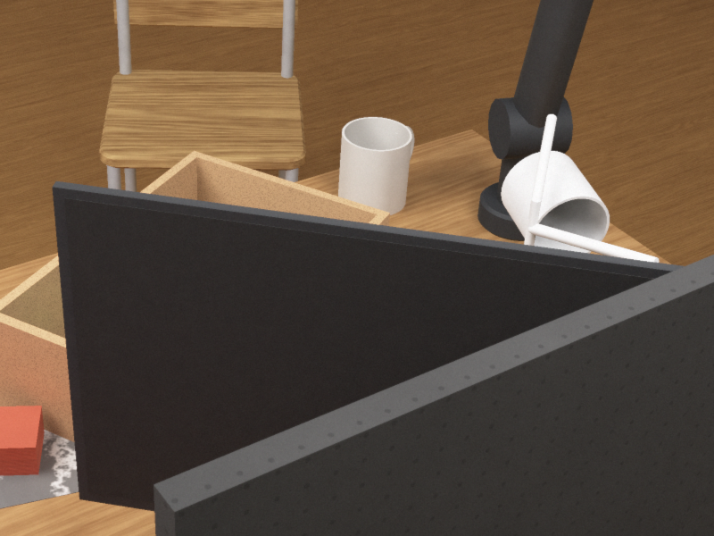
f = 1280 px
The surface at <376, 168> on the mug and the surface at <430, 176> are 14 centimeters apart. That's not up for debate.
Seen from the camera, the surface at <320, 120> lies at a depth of 345.8 centimeters.
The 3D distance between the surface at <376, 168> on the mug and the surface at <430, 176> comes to 14 centimeters.
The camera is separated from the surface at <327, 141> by 336.3 centimeters.
